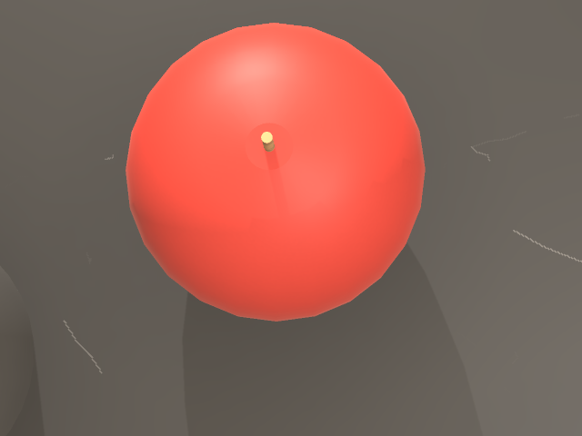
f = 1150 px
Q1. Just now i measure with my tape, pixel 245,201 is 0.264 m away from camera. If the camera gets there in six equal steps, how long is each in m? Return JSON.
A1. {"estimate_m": 0.044}

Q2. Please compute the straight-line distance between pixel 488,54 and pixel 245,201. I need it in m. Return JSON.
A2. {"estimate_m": 0.11}

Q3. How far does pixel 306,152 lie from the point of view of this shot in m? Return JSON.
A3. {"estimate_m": 0.264}

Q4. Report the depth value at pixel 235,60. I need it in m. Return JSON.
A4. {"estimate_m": 0.273}

